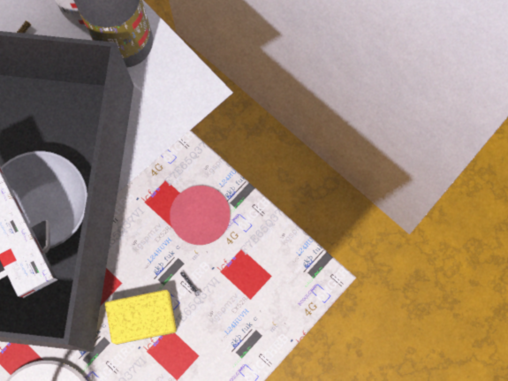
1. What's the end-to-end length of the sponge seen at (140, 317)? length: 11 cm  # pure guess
My estimate is 9 cm.
